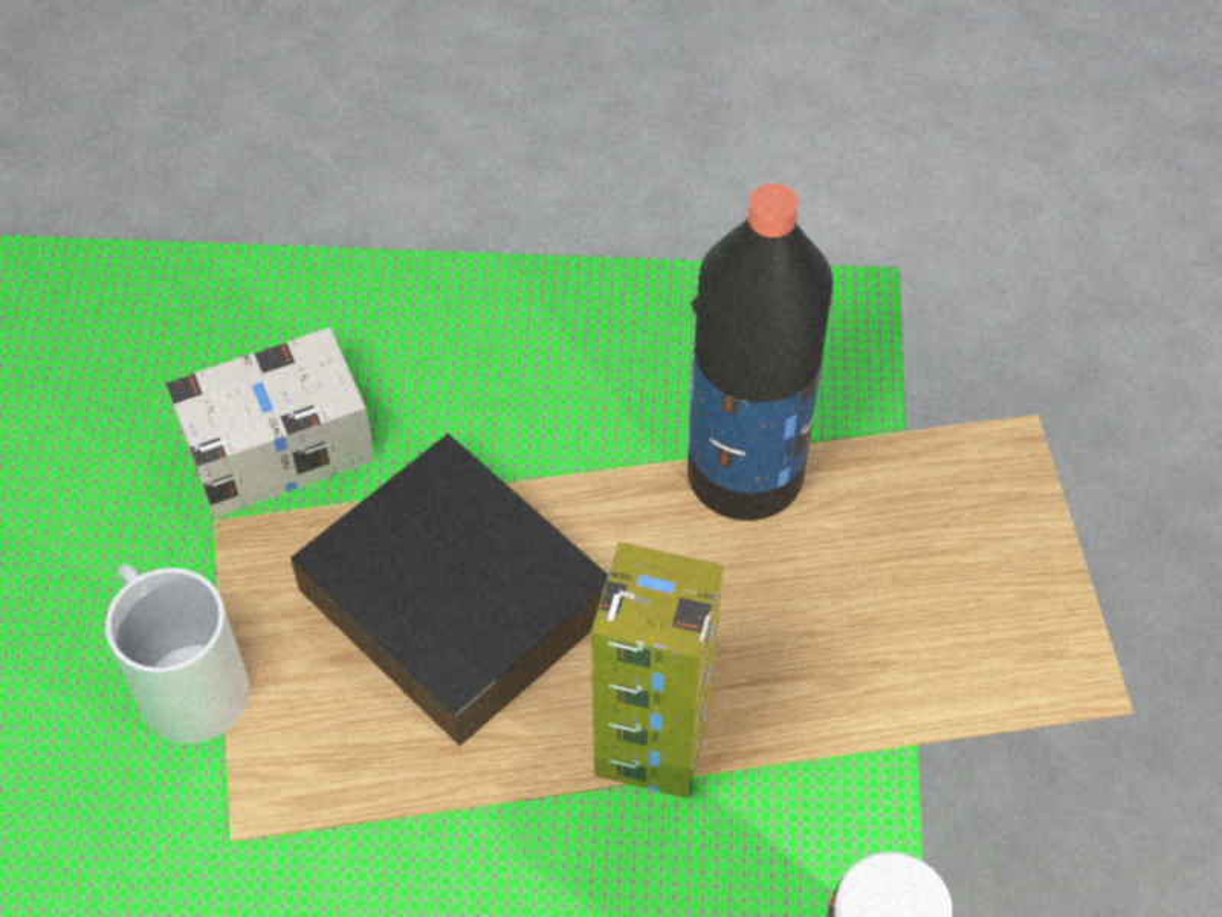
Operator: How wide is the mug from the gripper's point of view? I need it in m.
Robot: 0.07 meters
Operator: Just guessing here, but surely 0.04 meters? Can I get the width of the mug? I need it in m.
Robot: About 0.07 meters across.
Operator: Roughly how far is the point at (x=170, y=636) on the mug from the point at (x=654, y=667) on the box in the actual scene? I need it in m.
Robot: 0.38 meters
